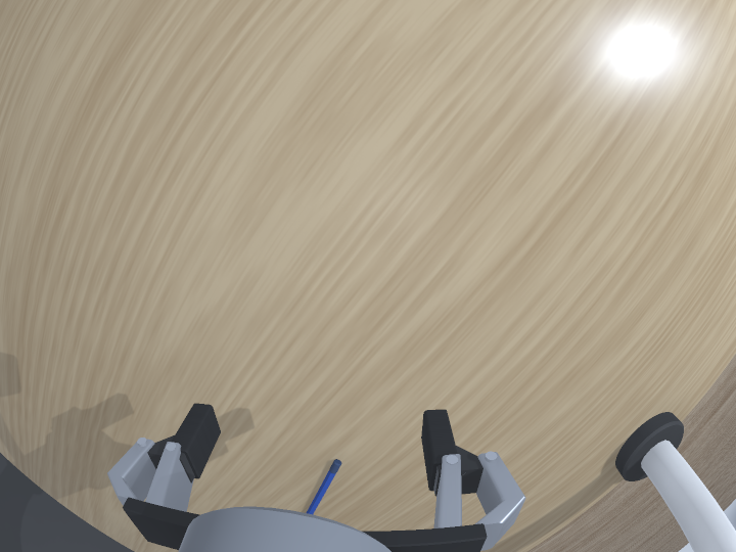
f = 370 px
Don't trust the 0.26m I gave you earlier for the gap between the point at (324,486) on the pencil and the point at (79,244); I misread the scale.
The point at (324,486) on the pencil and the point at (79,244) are 0.28m apart.
